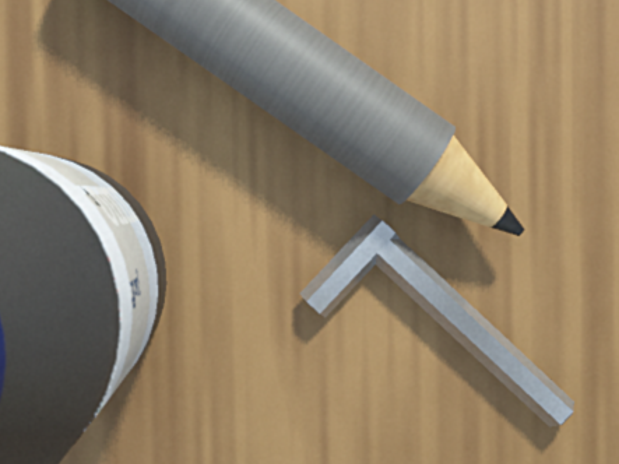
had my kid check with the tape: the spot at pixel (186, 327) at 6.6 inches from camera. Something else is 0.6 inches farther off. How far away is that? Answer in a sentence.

That would be 7.2 inches.

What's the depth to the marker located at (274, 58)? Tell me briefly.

5.9 inches from the camera.

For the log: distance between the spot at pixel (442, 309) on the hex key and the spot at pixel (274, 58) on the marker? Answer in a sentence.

It comes to 2.1 inches.

